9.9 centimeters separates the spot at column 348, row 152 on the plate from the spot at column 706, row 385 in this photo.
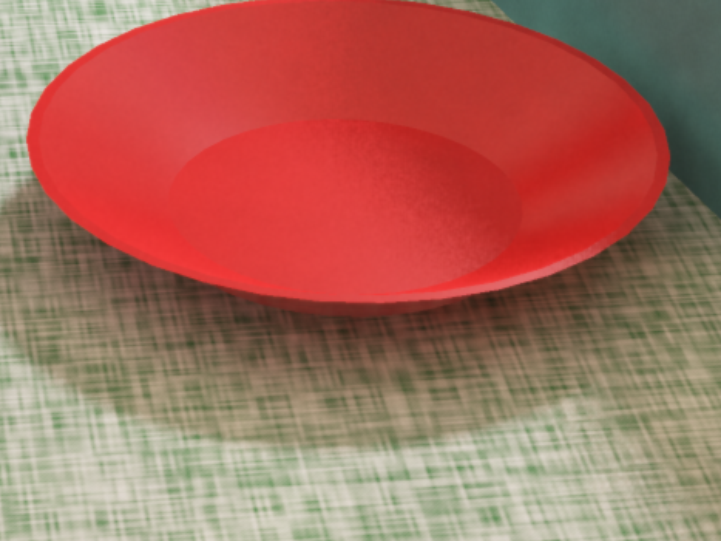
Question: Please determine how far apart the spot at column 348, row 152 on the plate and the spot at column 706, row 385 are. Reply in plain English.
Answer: A straight line from the spot at column 348, row 152 on the plate to the spot at column 706, row 385 would be 9.9 centimeters long.

